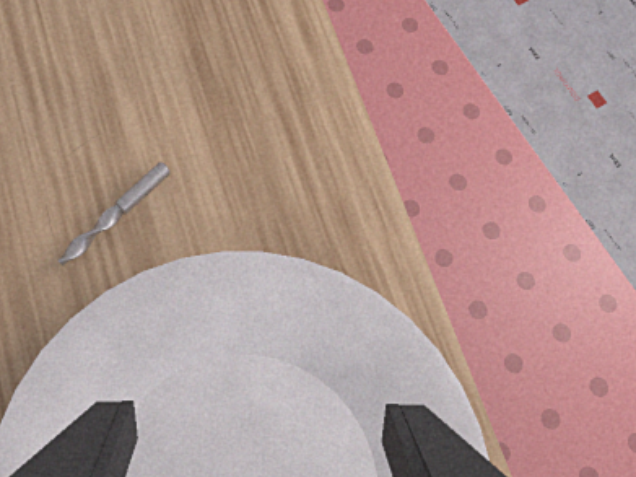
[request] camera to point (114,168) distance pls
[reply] 24.8cm
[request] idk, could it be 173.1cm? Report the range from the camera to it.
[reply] 24.8cm
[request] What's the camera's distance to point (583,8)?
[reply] 150.7cm
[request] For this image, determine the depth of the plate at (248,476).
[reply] 21.4cm
